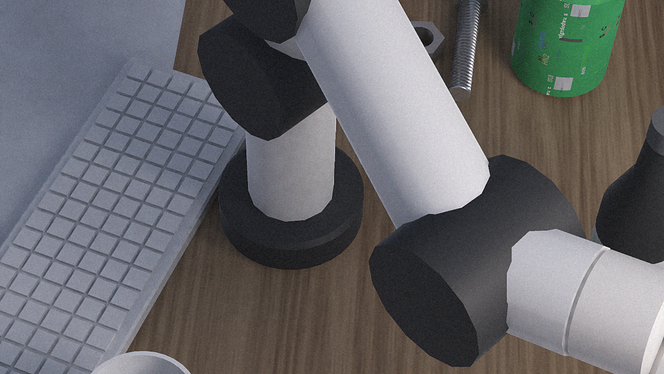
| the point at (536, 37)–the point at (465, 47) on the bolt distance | 73 millimeters. |
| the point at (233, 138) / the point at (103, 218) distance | 130 millimeters. |
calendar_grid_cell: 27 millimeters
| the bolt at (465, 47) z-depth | 1165 millimeters. |
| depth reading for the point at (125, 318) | 1003 millimeters. |
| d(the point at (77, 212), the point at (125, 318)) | 107 millimeters. |
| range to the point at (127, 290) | 1014 millimeters. |
